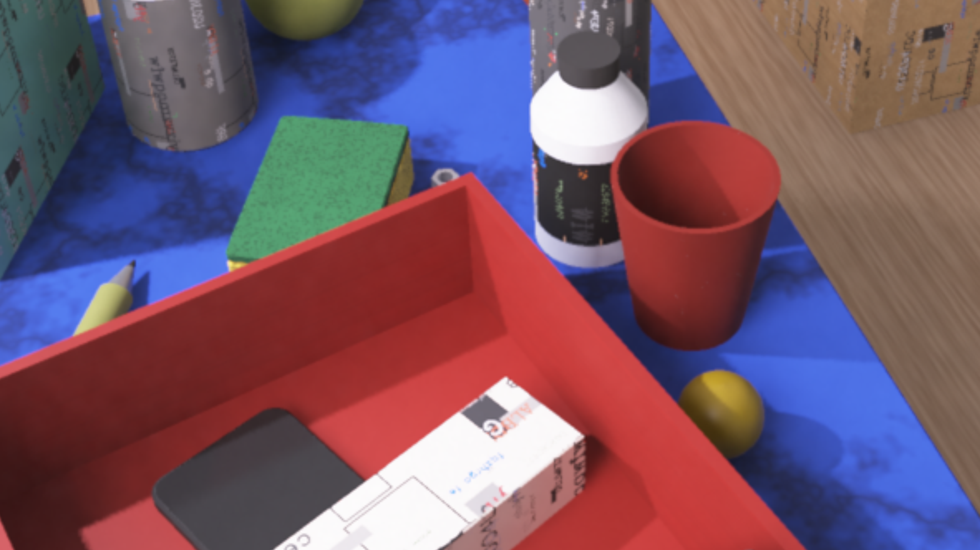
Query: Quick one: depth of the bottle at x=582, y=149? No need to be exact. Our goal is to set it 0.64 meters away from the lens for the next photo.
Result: That's 0.79 meters.
